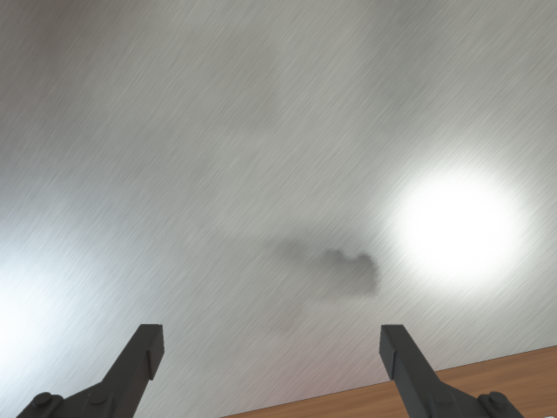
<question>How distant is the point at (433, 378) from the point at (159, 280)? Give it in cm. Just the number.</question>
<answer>20.3</answer>
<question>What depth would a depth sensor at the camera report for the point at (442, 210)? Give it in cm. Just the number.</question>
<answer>24.1</answer>
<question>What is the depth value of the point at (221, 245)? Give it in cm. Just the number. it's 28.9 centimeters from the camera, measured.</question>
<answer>28.9</answer>
